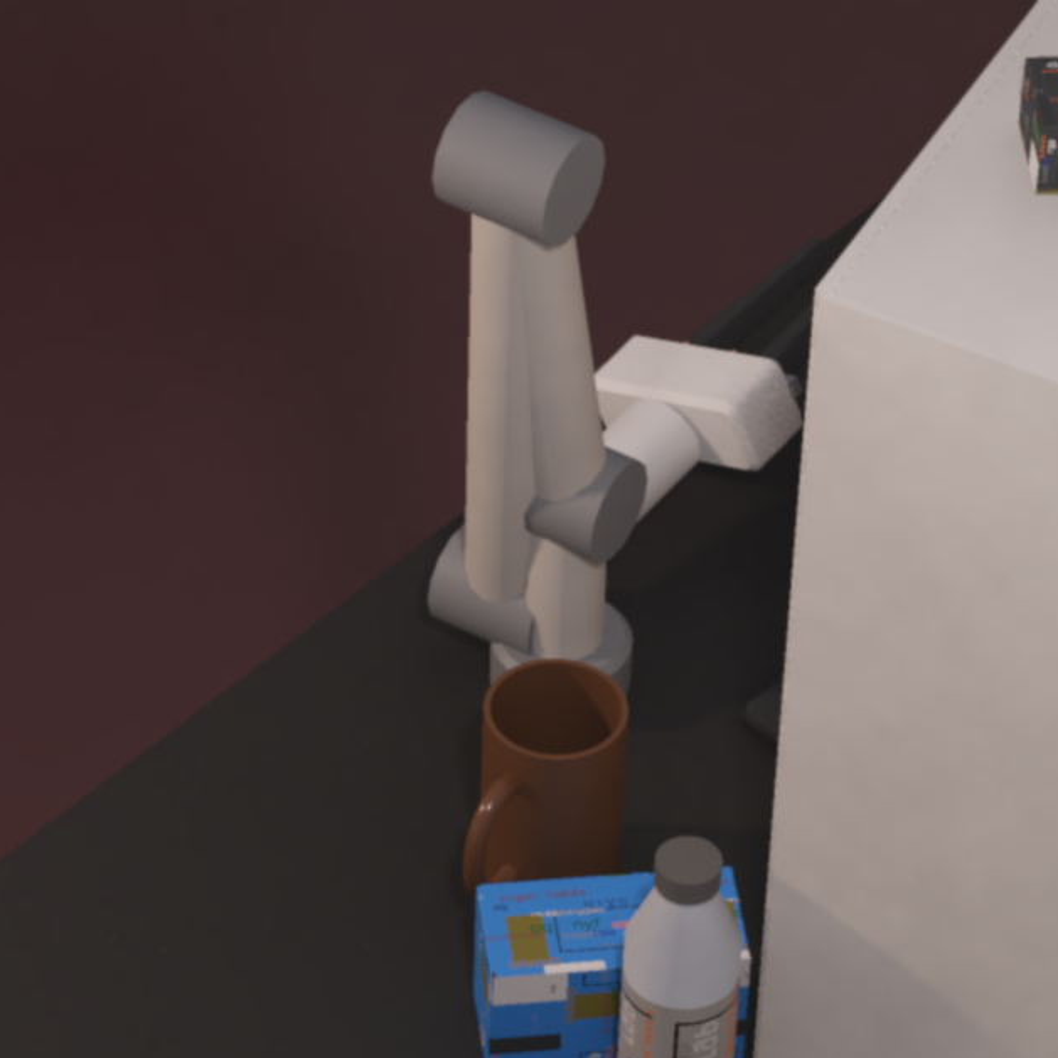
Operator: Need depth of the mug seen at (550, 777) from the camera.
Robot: About 2.6 m.
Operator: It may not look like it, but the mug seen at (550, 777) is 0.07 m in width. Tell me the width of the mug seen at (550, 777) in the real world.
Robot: 0.07 m.
